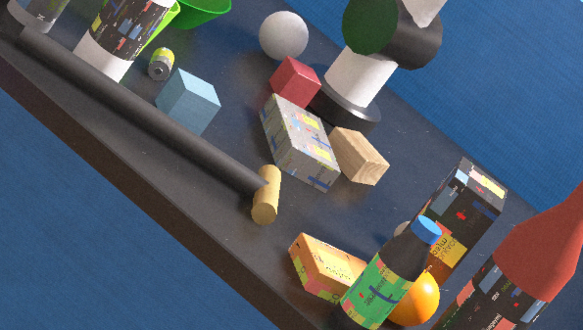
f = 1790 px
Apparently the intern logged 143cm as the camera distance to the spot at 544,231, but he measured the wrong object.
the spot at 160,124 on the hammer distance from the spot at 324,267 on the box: 24cm
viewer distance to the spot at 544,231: 176cm
